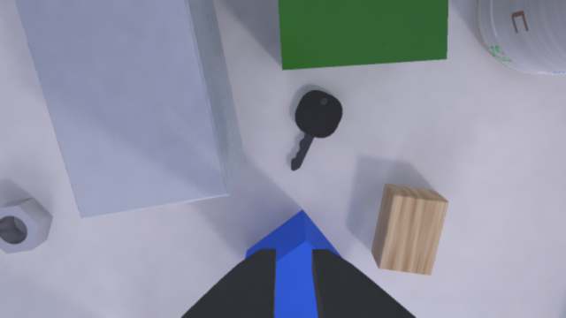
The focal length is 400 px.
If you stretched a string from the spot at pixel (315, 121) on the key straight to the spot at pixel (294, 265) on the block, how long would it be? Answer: About 73 millimetres, straight-line.
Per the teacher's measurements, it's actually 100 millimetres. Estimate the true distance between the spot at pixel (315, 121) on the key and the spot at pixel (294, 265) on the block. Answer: 100 millimetres
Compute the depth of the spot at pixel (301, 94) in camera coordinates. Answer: 283 millimetres from the camera.
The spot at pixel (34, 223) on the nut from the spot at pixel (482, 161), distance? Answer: 329 millimetres
